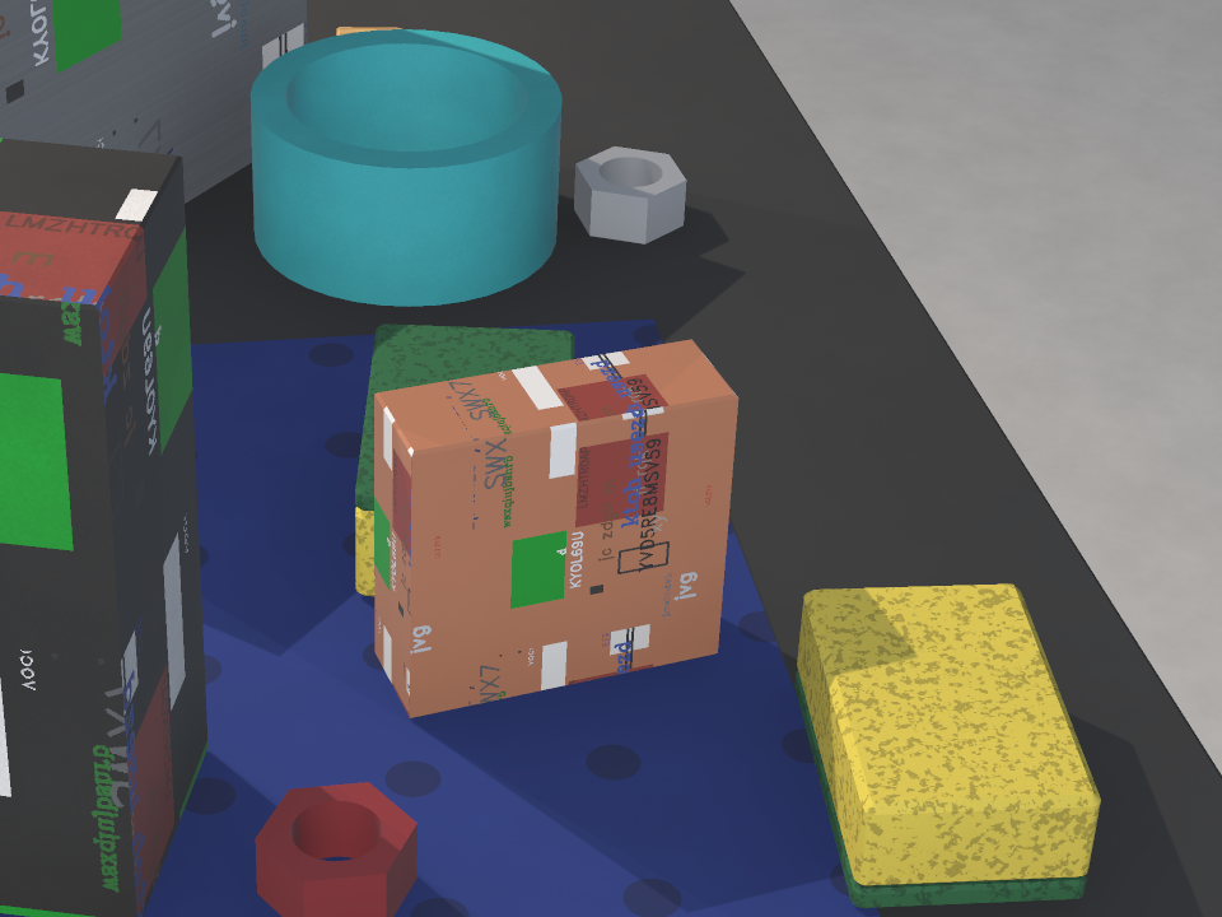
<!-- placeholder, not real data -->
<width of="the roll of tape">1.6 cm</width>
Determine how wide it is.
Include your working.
Distance ~ 88.6 cm
Edge pixels: (252, 168), (558, 168)
Span in pixels = 558 - 252 = 306 px
Focal length ~ 2840 px
Real span = distance * span in pixels / focal length = 88.6 * 306 / 2840 = 9.5 cm
